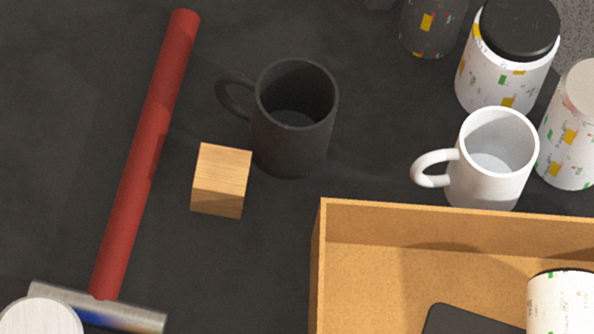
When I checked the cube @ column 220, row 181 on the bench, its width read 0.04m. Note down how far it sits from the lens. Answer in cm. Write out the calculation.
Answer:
Real span ≈ 4.0 cm (from the question)
Edges: (194, 176), (245, 185)
Span in pixels = √((245 - 194)² + (185 - 176)²) = 52 px
Focal length ≈ 1920 px
Depth = focal length × real span / span in pixels = 1920 × 4.0 / 52 = 147.7 cm
